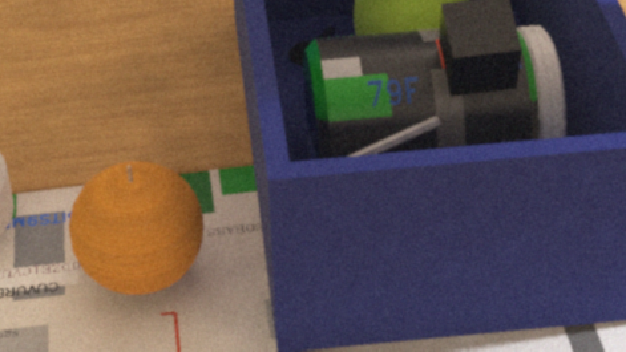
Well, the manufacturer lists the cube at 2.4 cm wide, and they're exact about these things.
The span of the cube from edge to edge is 2.4 cm.
